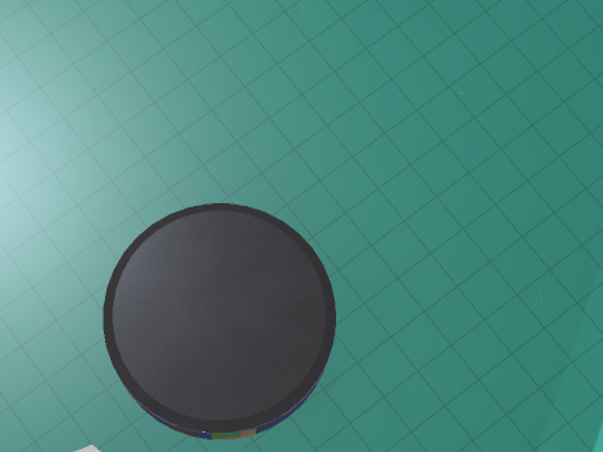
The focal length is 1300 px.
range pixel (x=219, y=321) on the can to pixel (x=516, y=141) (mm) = 147
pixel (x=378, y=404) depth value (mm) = 499
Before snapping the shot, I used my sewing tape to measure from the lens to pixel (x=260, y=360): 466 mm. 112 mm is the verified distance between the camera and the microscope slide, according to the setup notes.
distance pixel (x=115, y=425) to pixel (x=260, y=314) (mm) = 74
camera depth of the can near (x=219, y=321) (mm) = 469
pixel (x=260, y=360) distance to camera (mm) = 466
